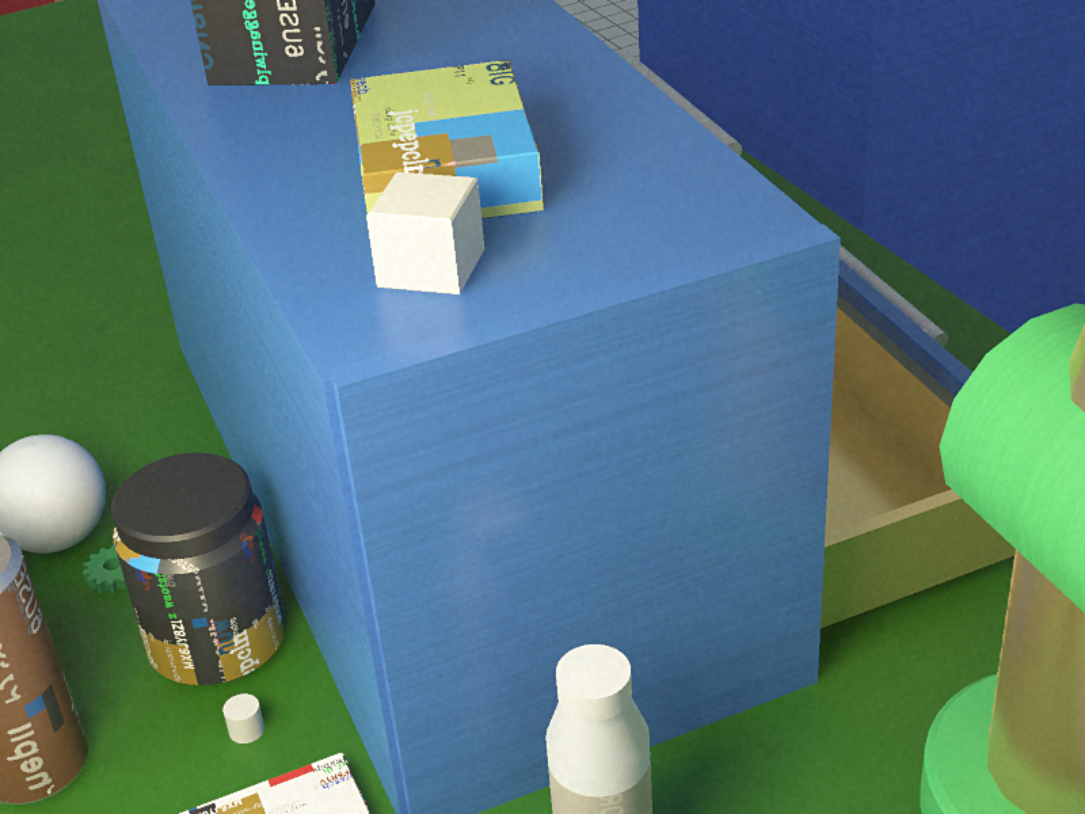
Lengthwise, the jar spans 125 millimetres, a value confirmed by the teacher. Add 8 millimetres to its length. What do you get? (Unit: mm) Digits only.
133
